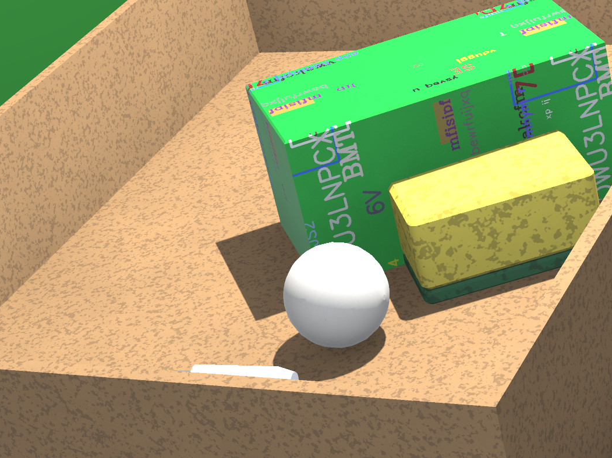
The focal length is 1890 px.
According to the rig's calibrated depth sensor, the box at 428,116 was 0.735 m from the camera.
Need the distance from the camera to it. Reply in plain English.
You said it's 0.735 m.

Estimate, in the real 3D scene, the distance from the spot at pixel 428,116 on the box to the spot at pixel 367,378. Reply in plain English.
It comes to 0.111 m.

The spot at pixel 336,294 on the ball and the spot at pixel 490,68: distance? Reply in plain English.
0.118 m

